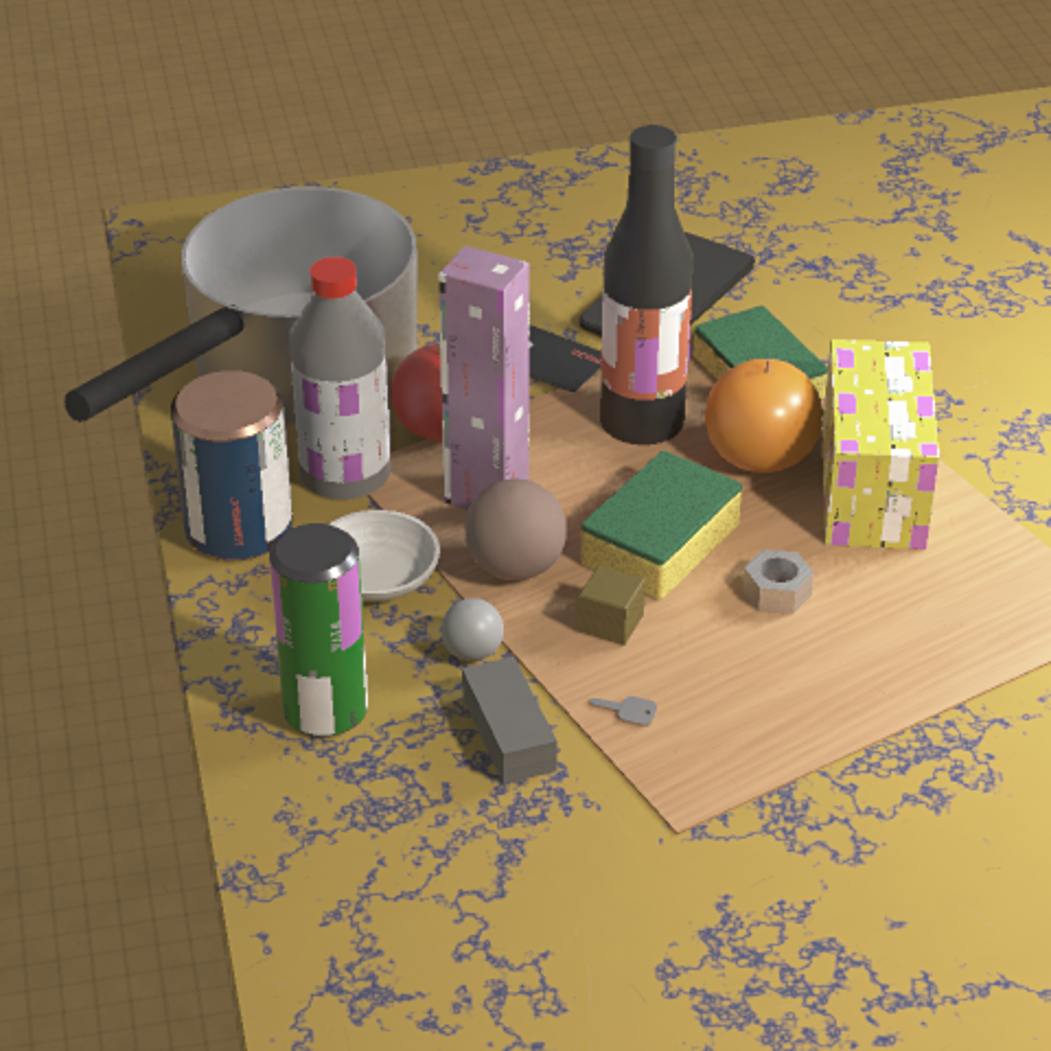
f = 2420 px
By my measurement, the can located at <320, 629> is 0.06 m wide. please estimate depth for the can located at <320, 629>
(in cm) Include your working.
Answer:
True size = 6.0 cm (given)
Opposite edges: (276, 633), (363, 625)
Size in pixels = √((363 - 276)² + (633 - 625)²) = 87 px
Depth = focal length · true size / size in pixels = 2420 · 6.0 / 87 = 166.9 cm
